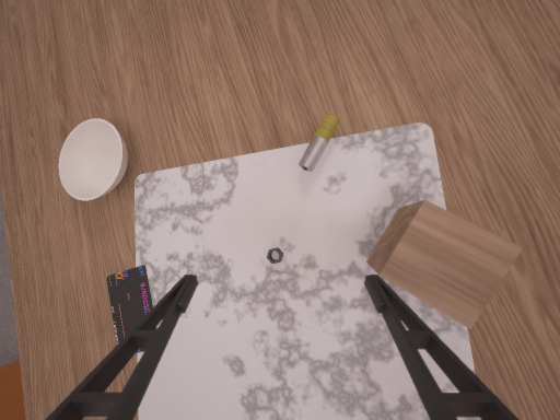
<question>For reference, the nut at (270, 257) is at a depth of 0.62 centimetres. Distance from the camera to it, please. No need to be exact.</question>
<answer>0.62 centimetres can't be right. It looks like about 19 centimetres.</answer>
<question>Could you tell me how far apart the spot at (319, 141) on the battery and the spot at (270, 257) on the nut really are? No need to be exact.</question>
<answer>Roughly 11 centimetres in a straight line.</answer>
